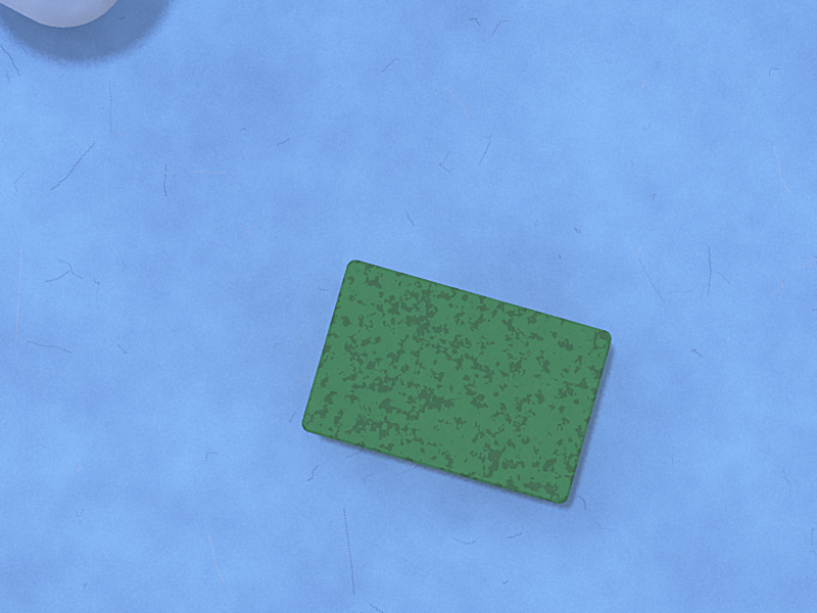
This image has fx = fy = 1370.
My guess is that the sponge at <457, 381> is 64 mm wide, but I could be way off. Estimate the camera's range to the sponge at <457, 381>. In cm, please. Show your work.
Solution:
Physical span ≈ 6.6 cm
Edge pixels: (432, 467), (481, 296)
Span in the image = sqrt((481 - 432)^2 + (467 - 296)^2) = 178 px
Depth = focal length * physical span / span in the image = 1370 * 6.6 / 178 = 50.8 cm
